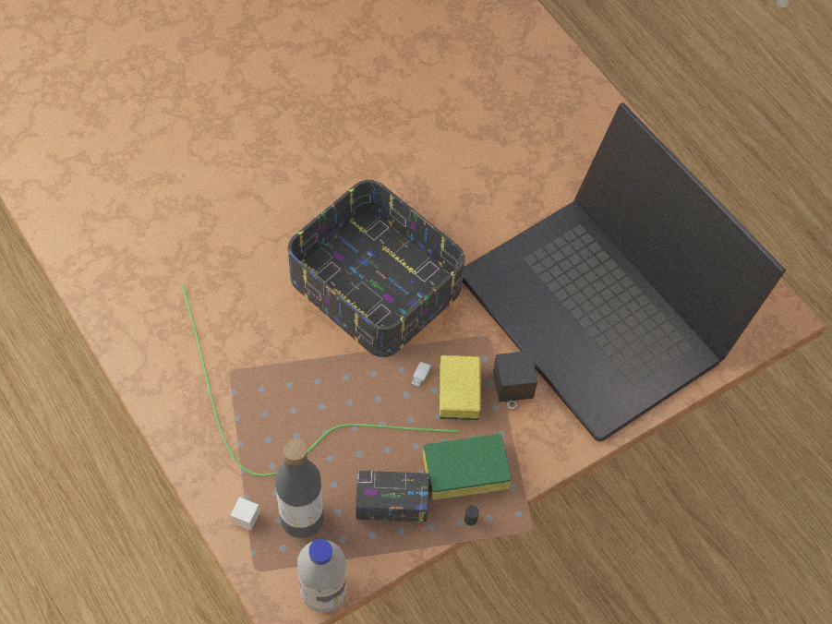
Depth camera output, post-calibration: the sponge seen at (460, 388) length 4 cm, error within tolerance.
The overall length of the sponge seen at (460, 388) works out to 4 cm.
